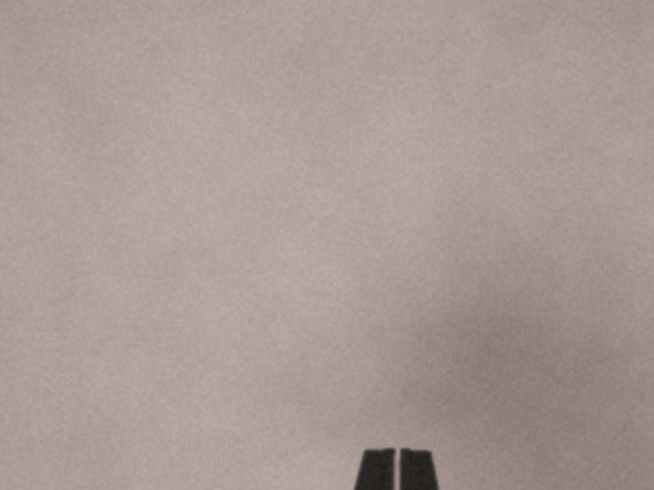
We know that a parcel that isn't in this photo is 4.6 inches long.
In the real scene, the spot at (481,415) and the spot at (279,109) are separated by 4.8 inches, point to point.
